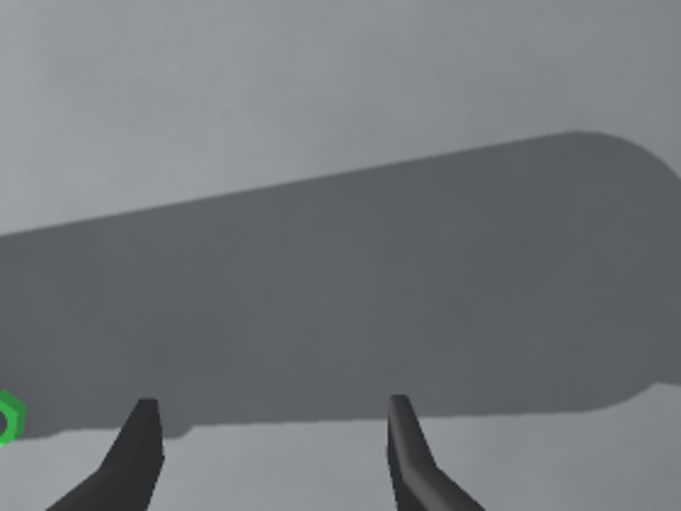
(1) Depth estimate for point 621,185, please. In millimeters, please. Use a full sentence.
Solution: Relative to the camera, point 621,185 sits at a depth of 228 millimetres.
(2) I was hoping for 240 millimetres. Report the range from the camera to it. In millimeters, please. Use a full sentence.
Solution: Point 621,185 sits 228 millimetres from the camera.
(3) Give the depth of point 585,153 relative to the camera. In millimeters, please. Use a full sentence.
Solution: Along the camera's viewing axis, point 585,153 is 225 millimetres out.
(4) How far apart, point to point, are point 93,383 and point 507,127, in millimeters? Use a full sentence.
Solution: The 3D distance between point 93,383 and point 507,127 comes to 169 millimetres.
